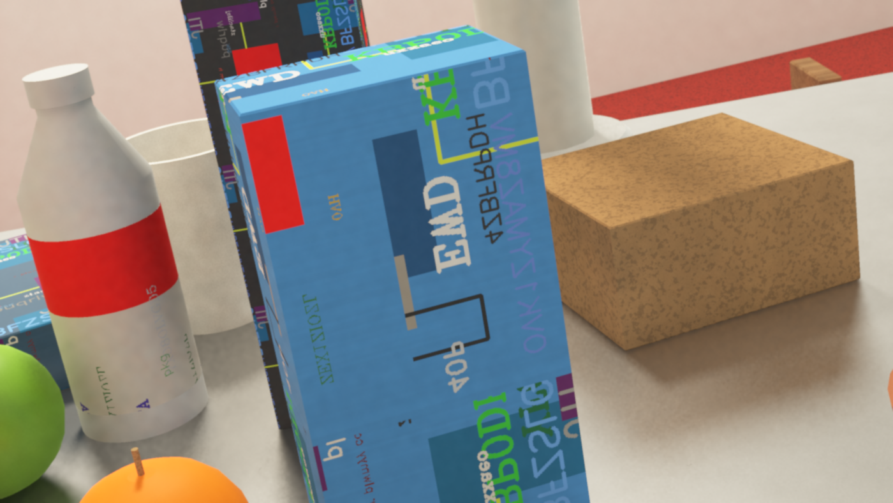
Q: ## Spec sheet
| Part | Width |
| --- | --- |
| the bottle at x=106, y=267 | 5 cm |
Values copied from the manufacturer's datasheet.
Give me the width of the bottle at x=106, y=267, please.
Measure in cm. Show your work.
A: Physical size ≈ 5.0 cm (given)
Answer: 5.0 cm
